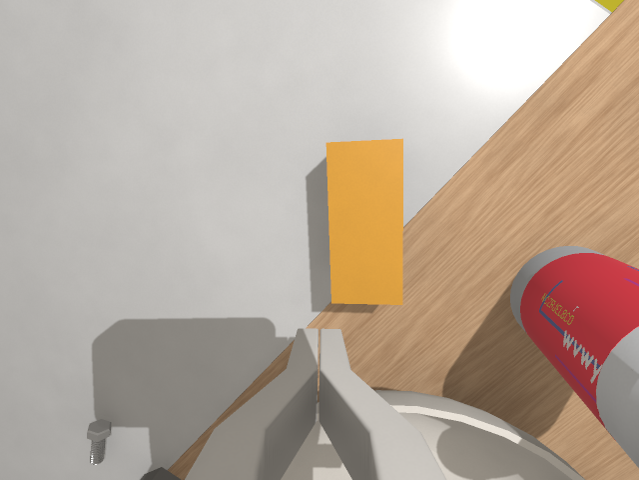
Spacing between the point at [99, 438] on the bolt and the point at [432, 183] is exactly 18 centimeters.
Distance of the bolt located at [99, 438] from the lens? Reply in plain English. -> 17.3 centimeters.
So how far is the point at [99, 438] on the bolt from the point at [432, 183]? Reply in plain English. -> 18 centimeters
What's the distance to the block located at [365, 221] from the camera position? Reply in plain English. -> 11.6 centimeters.
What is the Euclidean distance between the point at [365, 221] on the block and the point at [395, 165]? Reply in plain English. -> Straight line: 1.8 centimeters.
